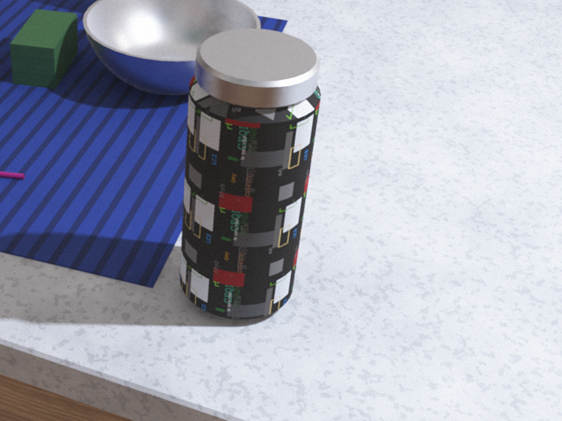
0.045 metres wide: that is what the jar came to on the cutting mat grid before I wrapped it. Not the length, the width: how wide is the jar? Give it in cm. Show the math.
Real span = 4.5 cm (given)
Answer: 4.5 cm
